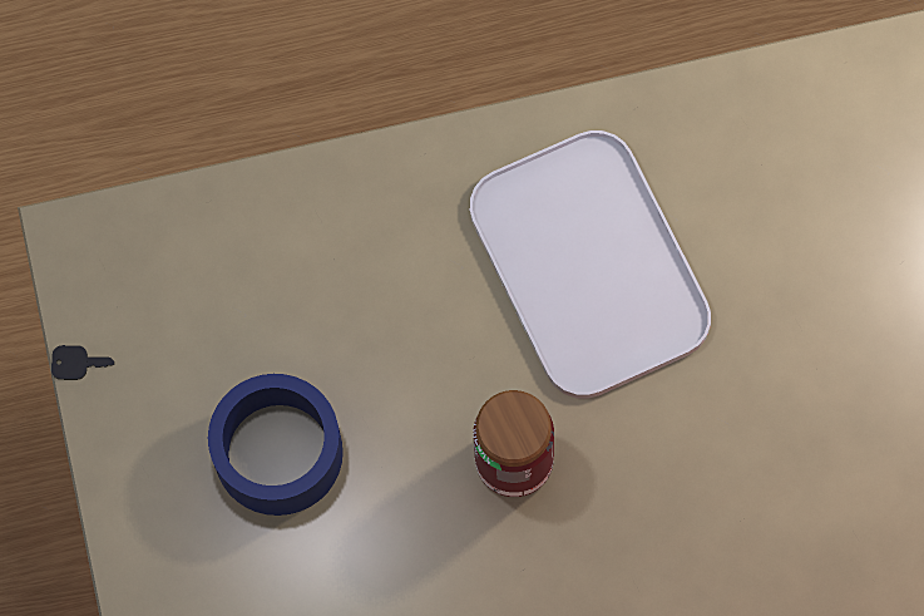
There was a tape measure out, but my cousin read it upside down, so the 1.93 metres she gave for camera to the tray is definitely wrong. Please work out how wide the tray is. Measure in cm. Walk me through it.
Distance ≈ 233.6 cm
Opposite edges: (512, 302), (668, 224)
Apparent span = √((668 - 512)² + (302 - 224)²) = 174 px
Focal length ≈ 3010 px
Physical span = distance · apparent span / focal length = 233.6 · 174 / 3010 = 13.5 cm
